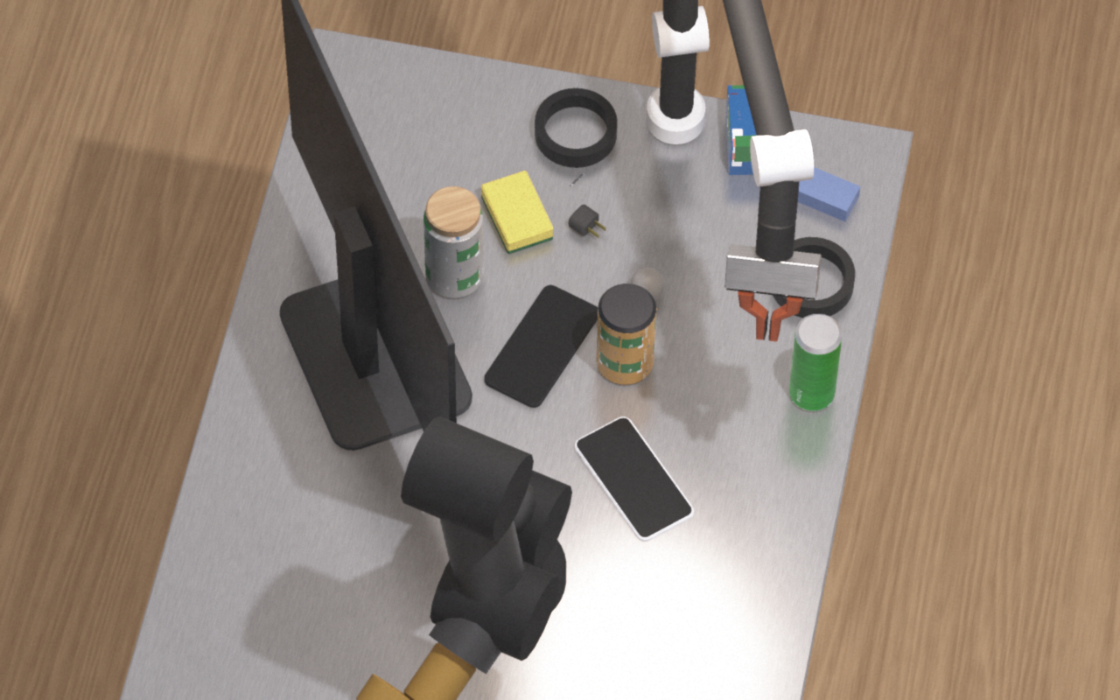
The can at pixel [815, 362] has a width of 0.05 m.
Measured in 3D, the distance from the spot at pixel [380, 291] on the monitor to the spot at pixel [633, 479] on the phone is 0.37 m.
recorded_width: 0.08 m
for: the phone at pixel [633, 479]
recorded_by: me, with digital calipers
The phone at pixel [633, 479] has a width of 0.08 m.
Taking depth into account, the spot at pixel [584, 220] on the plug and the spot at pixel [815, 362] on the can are 0.4 m apart.
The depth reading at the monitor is 5.23 m.
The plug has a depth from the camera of 5.53 m.
